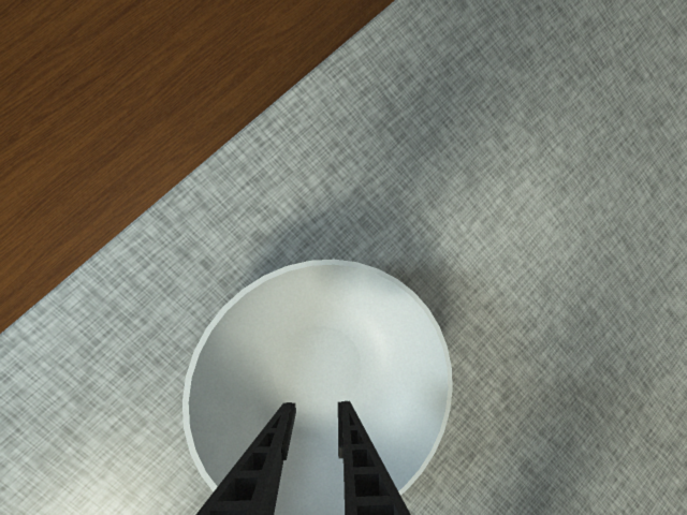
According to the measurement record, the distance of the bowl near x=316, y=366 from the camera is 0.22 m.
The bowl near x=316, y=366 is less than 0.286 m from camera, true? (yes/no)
yes

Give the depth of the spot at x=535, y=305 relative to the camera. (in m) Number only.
0.26

